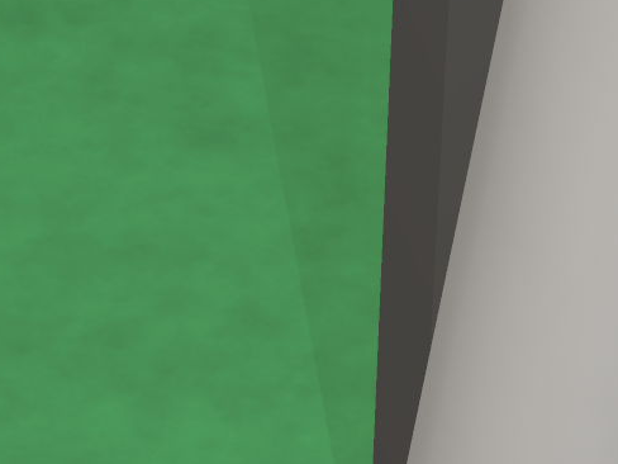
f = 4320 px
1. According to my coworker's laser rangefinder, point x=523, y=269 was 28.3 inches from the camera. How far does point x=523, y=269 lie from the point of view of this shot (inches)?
28.3 inches
